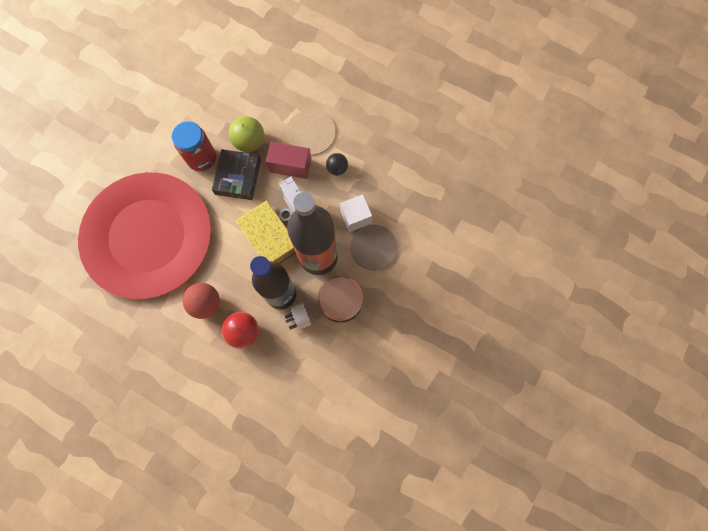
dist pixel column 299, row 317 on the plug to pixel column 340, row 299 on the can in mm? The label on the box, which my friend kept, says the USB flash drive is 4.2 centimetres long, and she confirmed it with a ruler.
83
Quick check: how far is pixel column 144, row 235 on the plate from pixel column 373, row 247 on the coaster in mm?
452
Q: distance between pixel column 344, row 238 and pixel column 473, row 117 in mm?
373
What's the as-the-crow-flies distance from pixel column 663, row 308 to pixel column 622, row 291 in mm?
81
